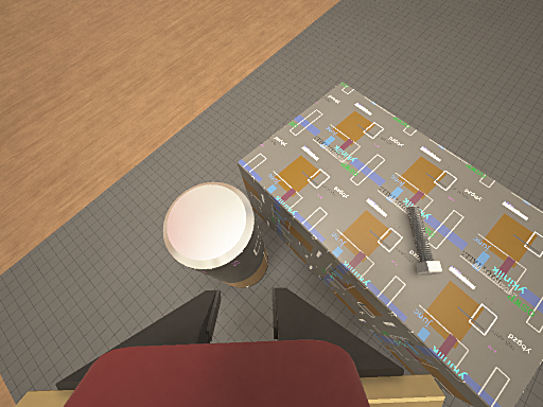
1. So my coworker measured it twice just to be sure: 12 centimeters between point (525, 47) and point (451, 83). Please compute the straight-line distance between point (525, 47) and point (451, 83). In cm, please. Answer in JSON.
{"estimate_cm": 12}
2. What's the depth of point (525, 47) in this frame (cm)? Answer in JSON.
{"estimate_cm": 30.5}
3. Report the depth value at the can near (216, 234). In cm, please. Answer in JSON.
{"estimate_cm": 11.1}
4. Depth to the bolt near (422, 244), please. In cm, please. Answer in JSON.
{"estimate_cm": 12.5}
